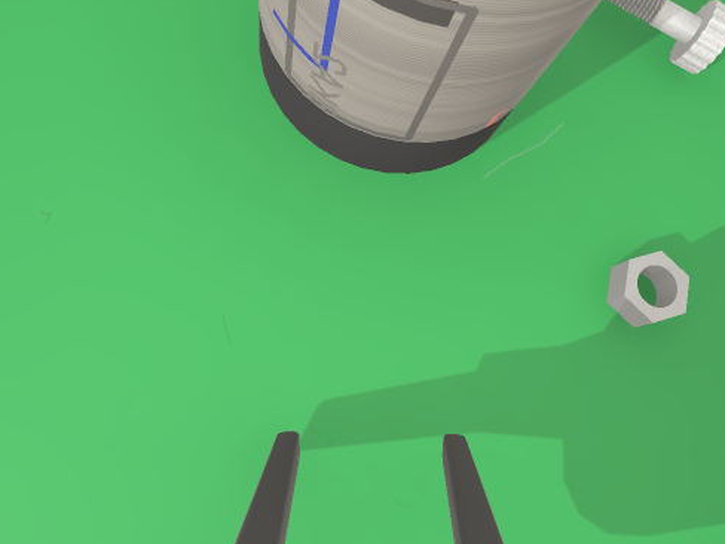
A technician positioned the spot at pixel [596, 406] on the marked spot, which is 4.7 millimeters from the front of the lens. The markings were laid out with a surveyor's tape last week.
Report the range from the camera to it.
4.7 millimeters can't be right. It looks like about 121 millimeters.
